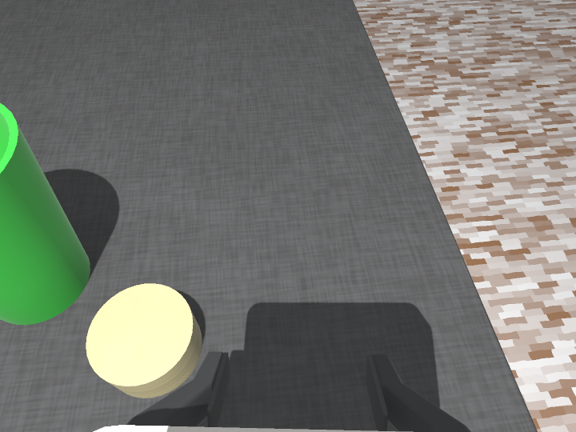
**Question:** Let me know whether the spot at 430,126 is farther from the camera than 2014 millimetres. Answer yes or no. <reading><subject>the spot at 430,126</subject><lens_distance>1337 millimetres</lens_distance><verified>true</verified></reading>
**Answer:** No.

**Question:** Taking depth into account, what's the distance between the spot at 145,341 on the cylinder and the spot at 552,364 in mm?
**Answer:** ~1007 millimetres.

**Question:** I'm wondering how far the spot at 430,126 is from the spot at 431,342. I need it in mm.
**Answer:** ~1264 millimetres.

